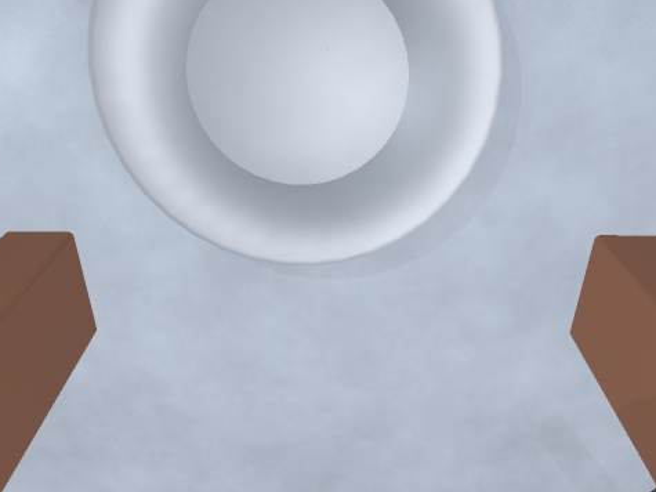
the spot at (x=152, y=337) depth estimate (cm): 32.8
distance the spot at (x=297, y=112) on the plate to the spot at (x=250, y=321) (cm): 12.3
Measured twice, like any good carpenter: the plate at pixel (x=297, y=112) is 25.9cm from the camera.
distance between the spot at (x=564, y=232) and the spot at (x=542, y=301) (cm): 4.2
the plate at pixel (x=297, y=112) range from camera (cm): 25.9
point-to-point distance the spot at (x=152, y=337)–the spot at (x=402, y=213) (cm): 16.2
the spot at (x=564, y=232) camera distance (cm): 28.9
